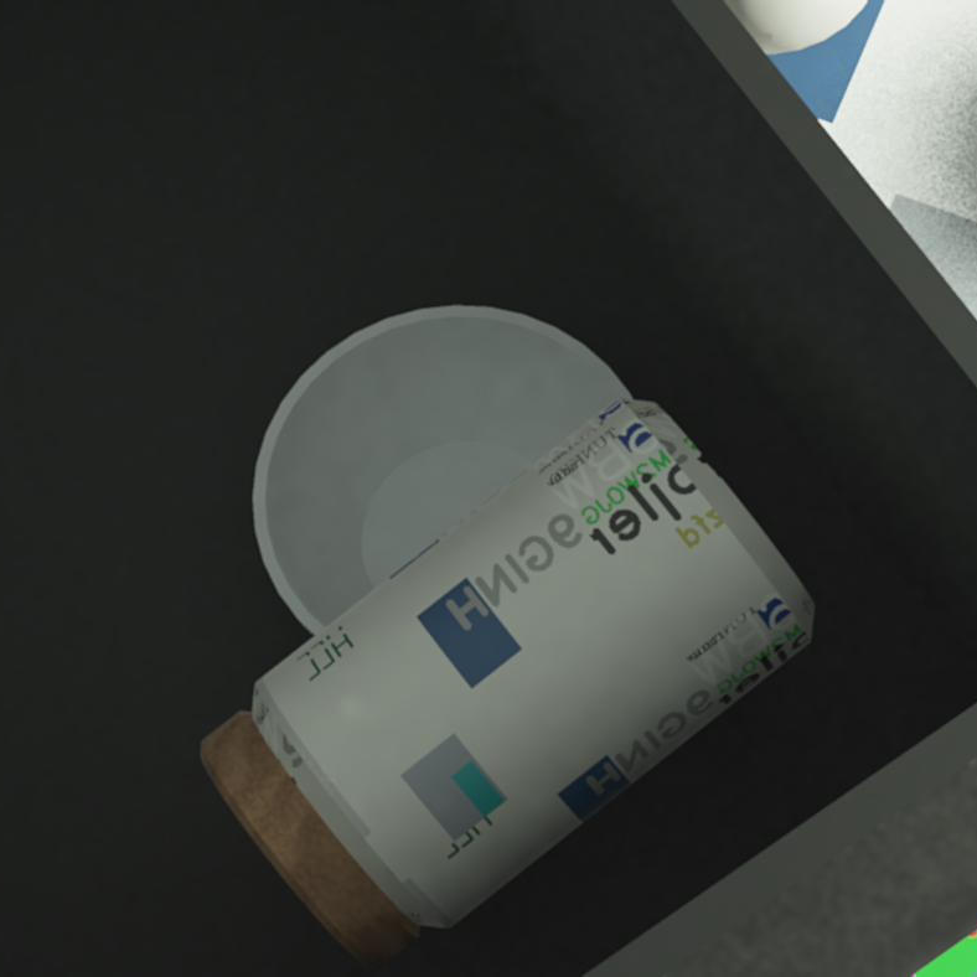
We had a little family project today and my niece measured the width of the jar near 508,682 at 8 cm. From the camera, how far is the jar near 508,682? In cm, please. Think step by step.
True span: about 8.0 cm, as given
Edge pixels: (410, 561), (603, 805)
Apparent span = sqrt((603 - 410)^2 + (805 - 561)^2) = 311 px
Focal length: about 3870 px
Depth = focal length * true span / apparent span = 3870 * 8.0 / 311 = 99.5 cm
